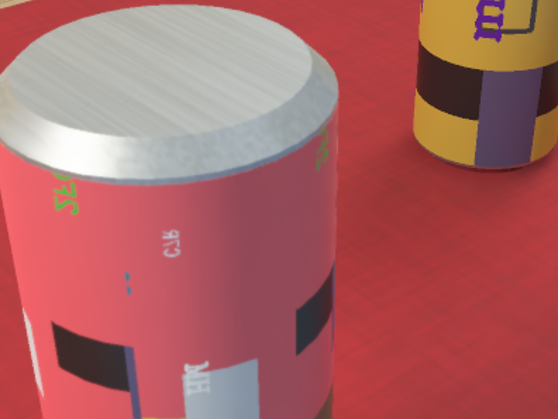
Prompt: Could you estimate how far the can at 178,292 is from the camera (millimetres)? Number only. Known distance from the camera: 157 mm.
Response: 157

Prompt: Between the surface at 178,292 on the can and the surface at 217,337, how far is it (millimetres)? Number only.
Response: 11

